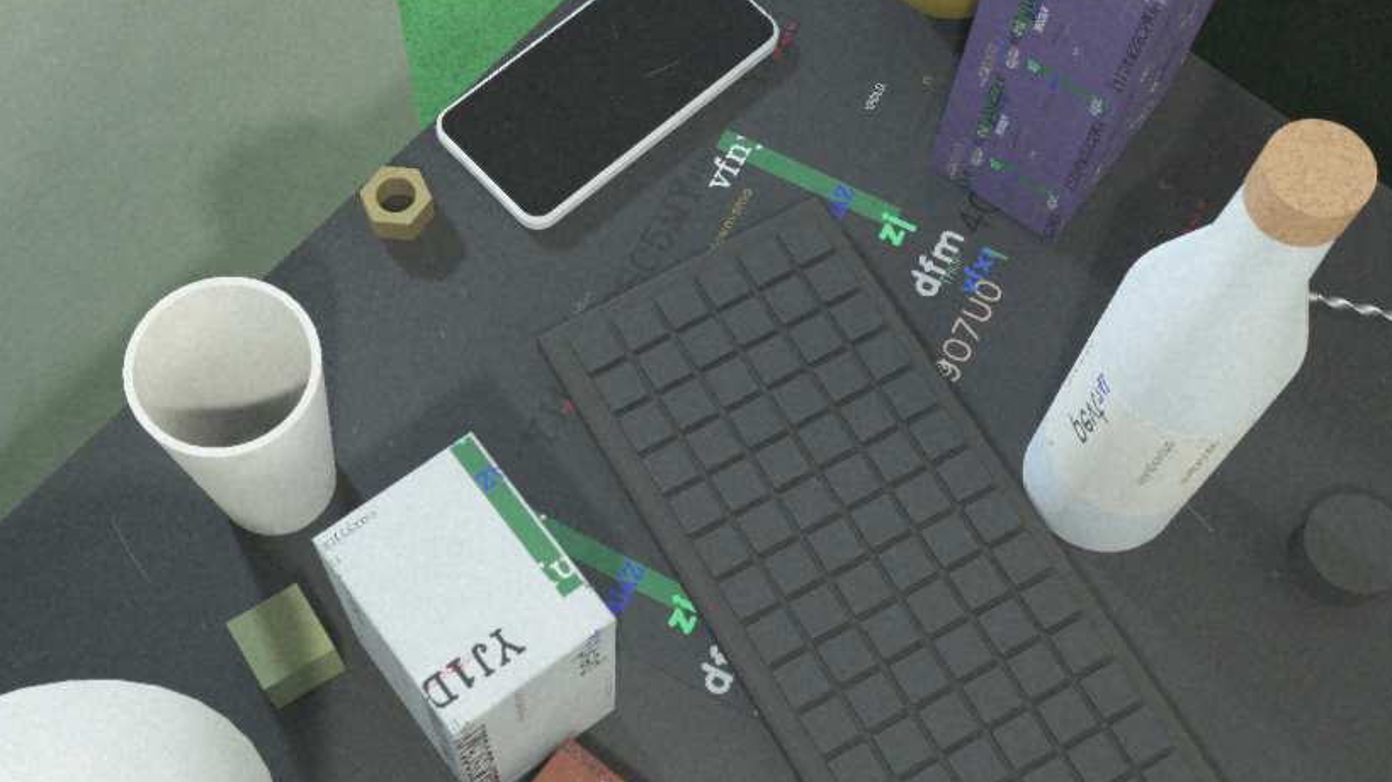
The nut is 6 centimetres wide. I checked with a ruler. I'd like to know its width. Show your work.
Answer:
True size = 6.0 cm, as given
So the width is 6.0 cm.
